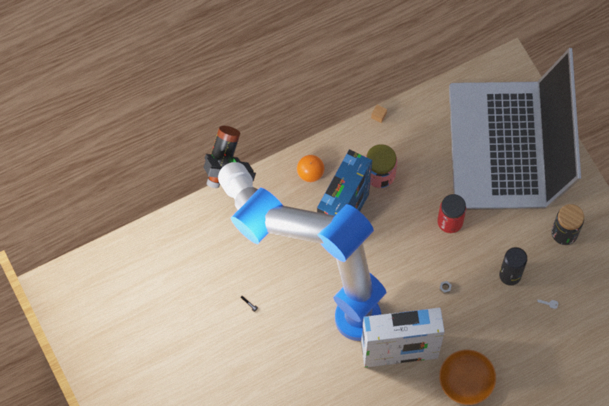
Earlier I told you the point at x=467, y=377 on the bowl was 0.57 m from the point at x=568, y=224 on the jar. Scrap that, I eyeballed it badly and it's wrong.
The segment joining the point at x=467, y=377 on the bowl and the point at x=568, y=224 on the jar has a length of 0.42 m.
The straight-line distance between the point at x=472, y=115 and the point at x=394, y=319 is 0.65 m.
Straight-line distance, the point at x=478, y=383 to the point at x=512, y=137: 0.62 m.
